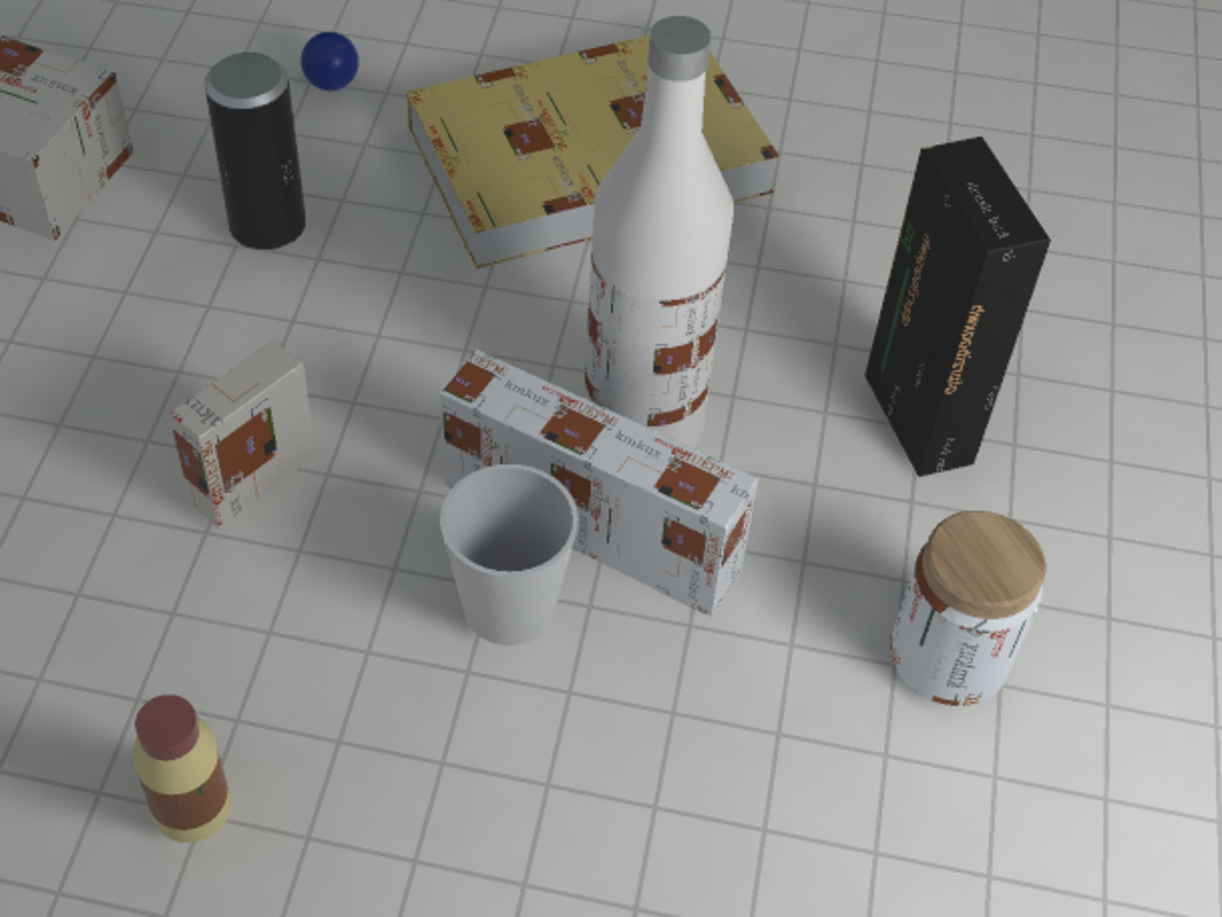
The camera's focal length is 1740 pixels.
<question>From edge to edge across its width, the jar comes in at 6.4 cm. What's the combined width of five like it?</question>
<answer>32 cm.</answer>
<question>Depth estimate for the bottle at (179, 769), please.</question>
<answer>87 cm.</answer>
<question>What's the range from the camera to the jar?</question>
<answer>89.9 cm.</answer>
